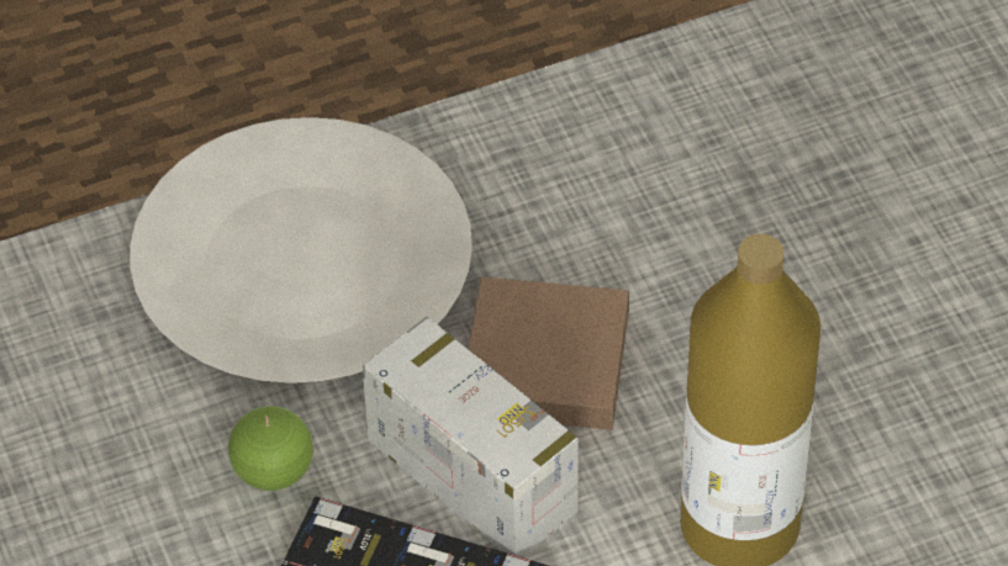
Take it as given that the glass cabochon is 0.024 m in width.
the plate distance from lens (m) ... 2.53
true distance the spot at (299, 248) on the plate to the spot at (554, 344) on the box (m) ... 0.23
